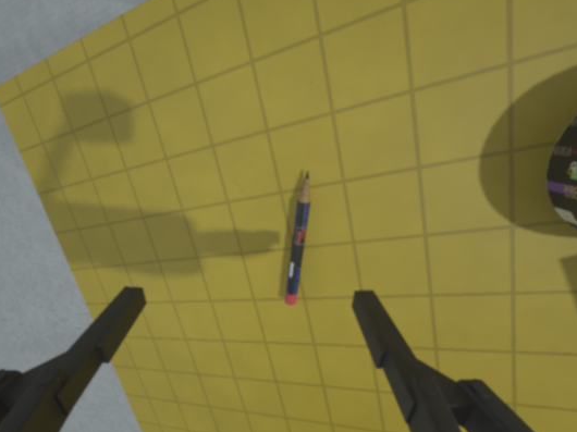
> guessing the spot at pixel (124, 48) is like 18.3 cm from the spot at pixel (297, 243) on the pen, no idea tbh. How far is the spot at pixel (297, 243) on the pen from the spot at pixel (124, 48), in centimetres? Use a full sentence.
The distance from the spot at pixel (297, 243) on the pen to the spot at pixel (124, 48) is 19 cm.
